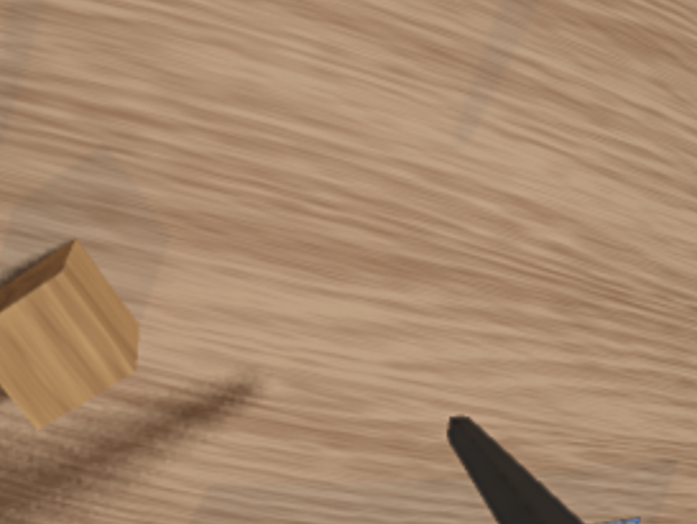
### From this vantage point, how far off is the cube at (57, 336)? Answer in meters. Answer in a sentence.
It's about 0.133 m away.

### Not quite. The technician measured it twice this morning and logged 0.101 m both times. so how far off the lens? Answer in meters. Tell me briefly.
Depth: 0.101 m.

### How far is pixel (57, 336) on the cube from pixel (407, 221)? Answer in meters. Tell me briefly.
0.061 m

